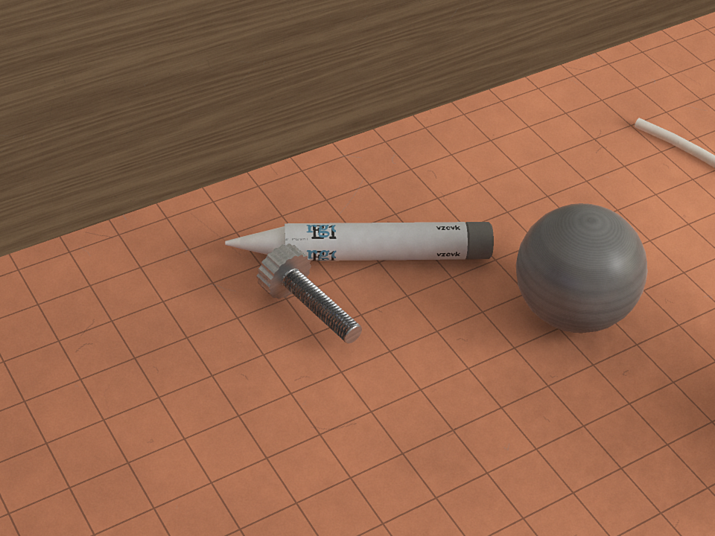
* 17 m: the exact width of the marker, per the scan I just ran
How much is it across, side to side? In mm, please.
Roughly 17 mm. The 17 m figure must have the wrong number or unit.

